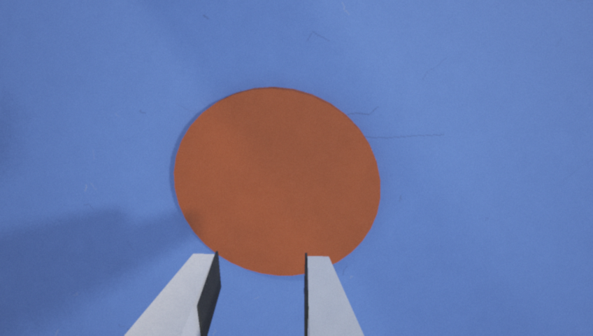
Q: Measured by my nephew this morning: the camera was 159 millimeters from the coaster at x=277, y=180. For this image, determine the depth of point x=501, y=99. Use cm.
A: 14 centimeters
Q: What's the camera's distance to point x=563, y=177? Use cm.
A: 15 centimeters
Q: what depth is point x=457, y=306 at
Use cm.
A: 18.2 centimeters
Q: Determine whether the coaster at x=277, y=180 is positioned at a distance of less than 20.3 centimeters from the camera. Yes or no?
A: Yes
